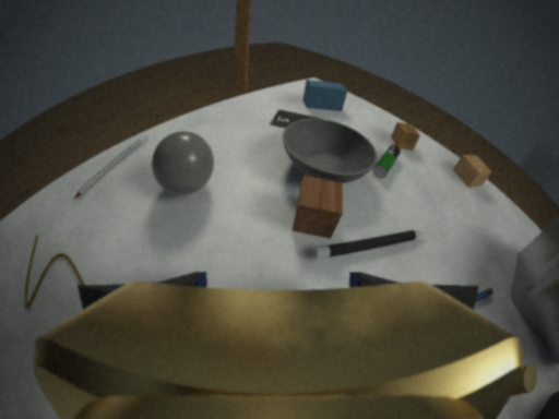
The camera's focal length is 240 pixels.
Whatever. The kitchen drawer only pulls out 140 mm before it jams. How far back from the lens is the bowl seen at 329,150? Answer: 278 mm.
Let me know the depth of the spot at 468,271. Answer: 189 mm.
